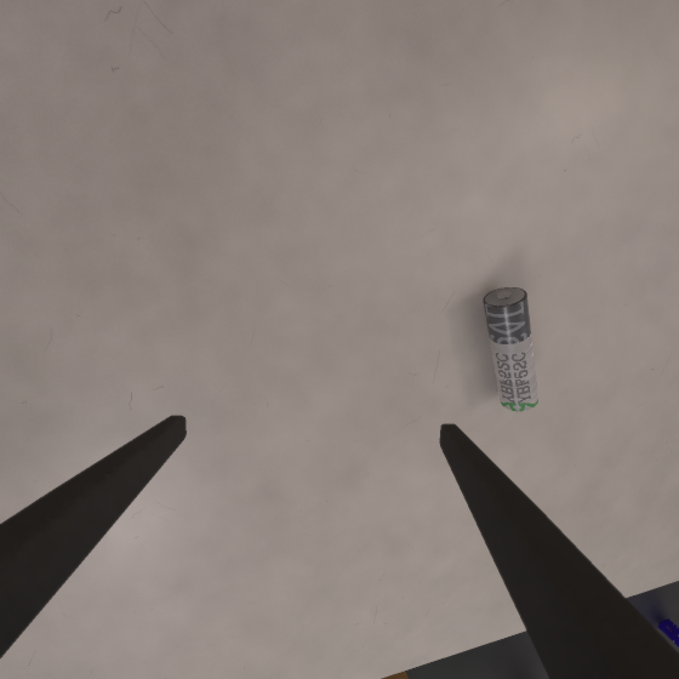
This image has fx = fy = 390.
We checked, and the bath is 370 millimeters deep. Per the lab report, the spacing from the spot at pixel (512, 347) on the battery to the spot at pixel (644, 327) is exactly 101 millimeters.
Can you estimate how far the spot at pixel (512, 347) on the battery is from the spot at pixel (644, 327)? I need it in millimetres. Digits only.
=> 101
